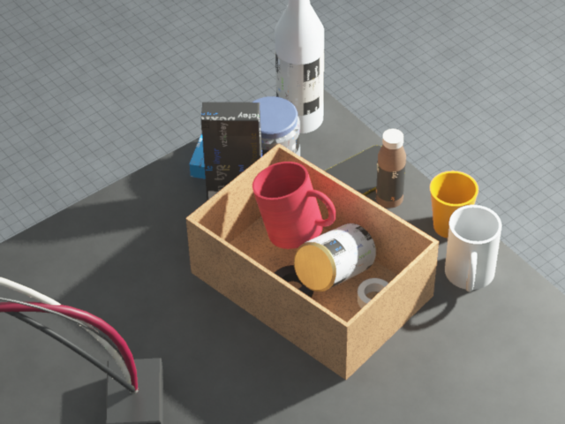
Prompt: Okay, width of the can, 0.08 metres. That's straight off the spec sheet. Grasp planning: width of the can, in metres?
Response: 0.08 metres wide.

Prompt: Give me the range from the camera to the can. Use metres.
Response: That's 2.25 metres.

